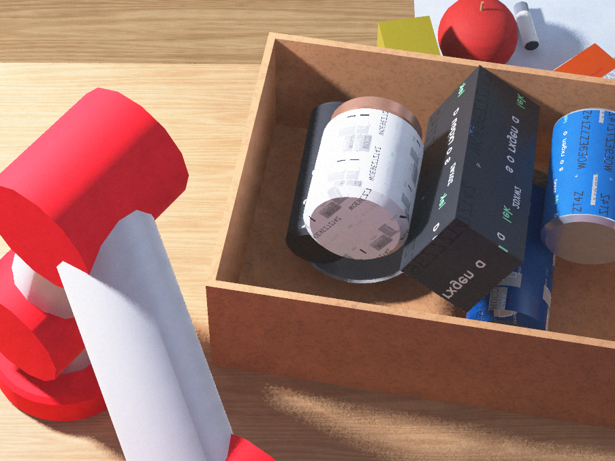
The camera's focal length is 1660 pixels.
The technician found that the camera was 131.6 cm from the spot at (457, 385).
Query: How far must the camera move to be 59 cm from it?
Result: That comes to 72.6 cm.
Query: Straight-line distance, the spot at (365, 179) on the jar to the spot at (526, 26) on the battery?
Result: Straight line: 36.5 cm.
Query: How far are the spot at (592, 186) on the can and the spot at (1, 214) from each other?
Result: It comes to 48.2 cm.
